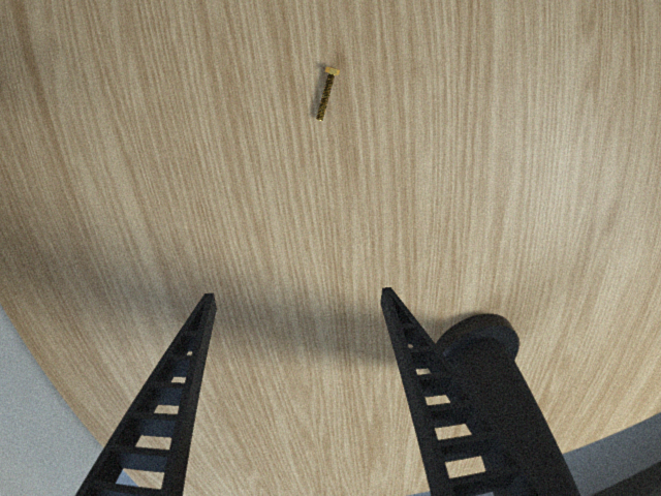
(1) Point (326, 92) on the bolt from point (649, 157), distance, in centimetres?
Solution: 30.3cm
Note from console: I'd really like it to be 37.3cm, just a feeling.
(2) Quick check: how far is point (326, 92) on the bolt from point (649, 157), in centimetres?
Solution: 30.3cm
